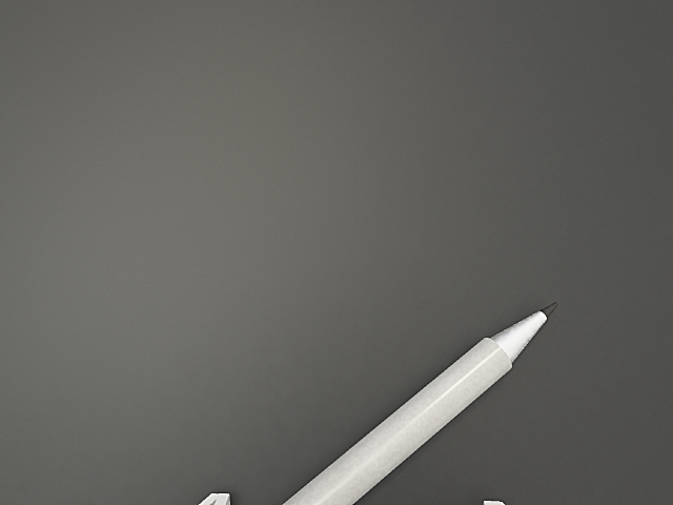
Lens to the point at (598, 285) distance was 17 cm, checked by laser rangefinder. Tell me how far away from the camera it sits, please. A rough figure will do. 17 cm
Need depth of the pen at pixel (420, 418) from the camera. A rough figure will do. approximately 14 cm
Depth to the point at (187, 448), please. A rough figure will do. approximately 14 cm
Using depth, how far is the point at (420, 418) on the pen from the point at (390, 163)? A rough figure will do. approximately 7 cm
